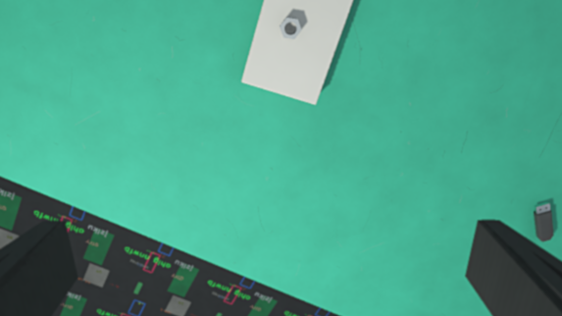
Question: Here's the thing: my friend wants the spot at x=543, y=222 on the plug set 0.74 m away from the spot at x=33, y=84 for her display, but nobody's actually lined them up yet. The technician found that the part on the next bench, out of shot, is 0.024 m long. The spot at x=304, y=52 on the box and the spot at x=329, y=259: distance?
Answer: 0.24 m

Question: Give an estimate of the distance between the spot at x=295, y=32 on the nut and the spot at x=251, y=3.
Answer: 0.054 m

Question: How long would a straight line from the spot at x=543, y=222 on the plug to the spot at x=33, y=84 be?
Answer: 0.538 m

